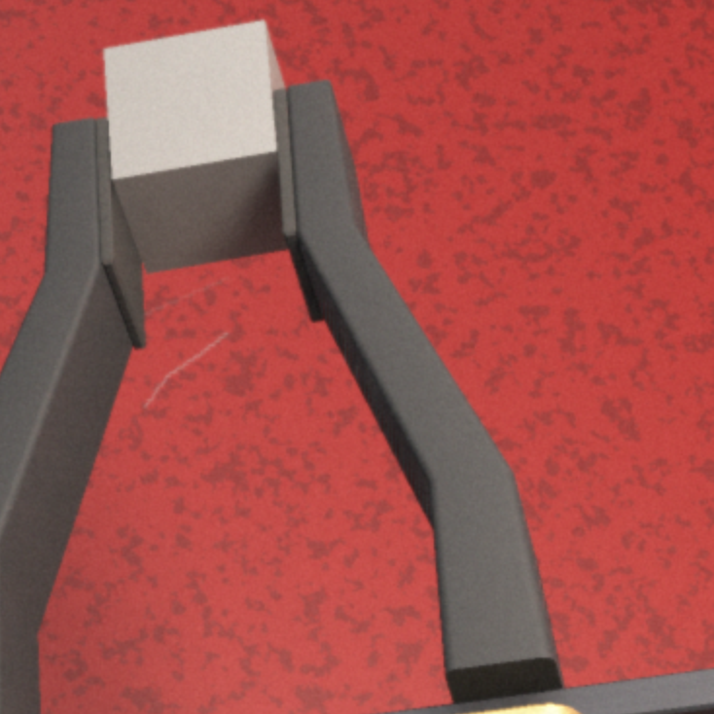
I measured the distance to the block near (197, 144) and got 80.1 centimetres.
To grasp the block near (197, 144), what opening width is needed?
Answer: 2.9 centimetres wide.
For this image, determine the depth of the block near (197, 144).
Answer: It's 80.1 centimetres away.
